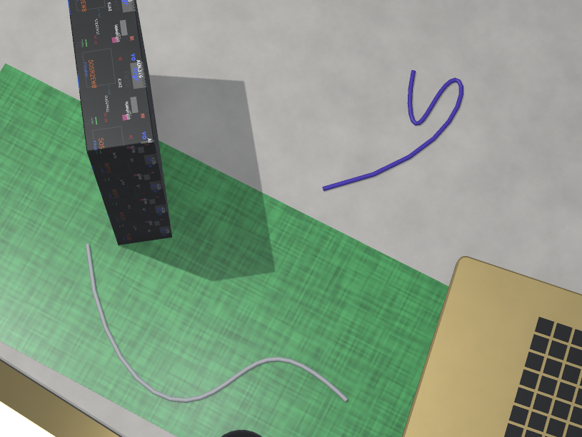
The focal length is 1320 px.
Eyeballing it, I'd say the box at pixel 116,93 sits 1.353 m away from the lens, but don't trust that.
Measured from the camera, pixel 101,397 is 1.326 m away.
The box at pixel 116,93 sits 1.11 m from the camera.
